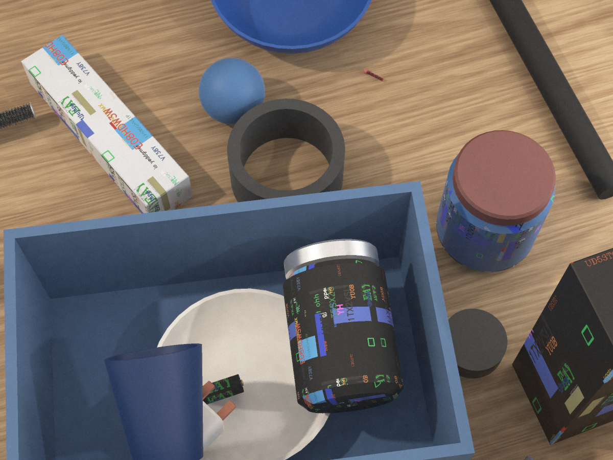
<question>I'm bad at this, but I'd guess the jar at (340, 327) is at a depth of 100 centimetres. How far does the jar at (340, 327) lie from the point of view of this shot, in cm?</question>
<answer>About 73.2 centimetres.</answer>
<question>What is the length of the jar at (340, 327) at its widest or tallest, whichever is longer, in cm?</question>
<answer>Looks like 12.4 centimetres.</answer>
